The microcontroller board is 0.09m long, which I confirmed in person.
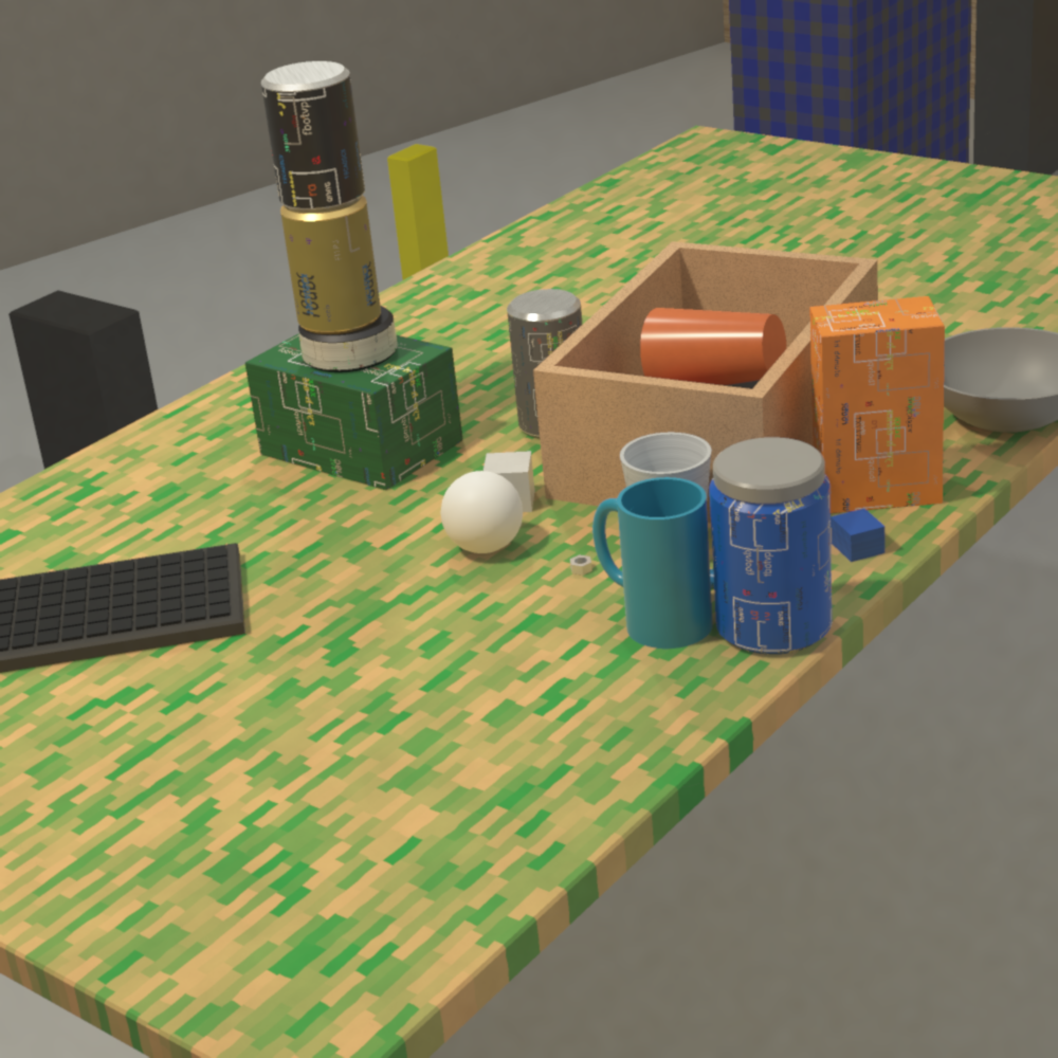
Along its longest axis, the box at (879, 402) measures 0.17m.
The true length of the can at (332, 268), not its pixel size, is 0.11m.
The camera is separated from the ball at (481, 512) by 1.59m.
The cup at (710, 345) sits 1.68m from the camera.
